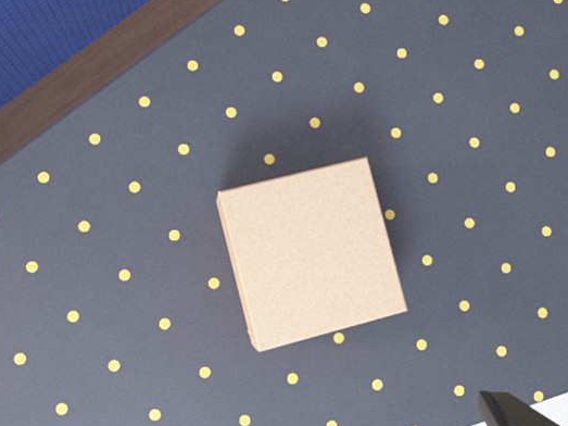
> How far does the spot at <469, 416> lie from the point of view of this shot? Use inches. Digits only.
11.5
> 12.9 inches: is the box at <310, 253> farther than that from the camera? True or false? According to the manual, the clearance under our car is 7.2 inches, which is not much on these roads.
false
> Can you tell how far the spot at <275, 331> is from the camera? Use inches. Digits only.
9.9
